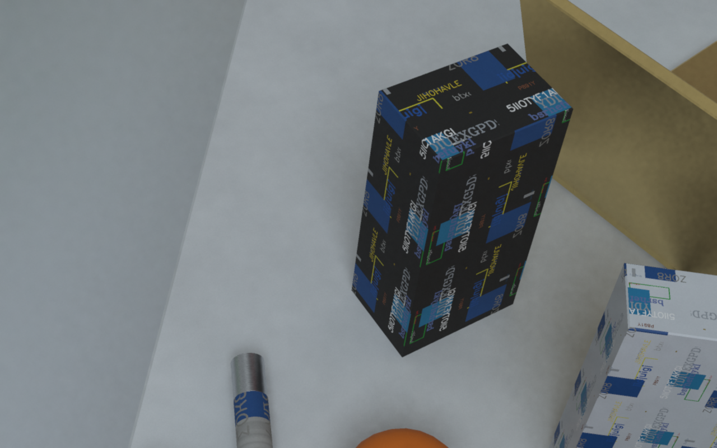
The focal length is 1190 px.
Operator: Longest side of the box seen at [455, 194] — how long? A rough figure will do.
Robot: I make the box seen at [455, 194] about 20cm.
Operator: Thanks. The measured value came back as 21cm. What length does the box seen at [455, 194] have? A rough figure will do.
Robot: 21cm, going by the figure you gave.
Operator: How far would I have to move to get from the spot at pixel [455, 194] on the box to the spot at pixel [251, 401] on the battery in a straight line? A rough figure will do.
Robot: It comes to 18cm.
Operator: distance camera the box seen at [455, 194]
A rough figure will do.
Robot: The camera is 68cm from the box seen at [455, 194].
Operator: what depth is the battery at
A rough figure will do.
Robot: That's 73cm.
